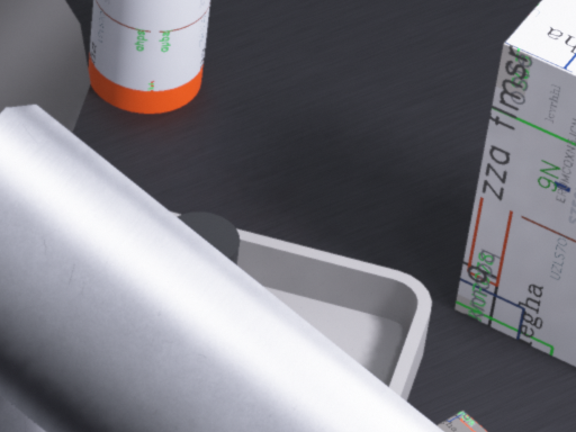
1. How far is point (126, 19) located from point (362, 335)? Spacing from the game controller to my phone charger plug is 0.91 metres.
Just about 0.203 metres.
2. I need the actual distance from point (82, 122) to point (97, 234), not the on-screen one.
Roughly 0.888 metres in a straight line.
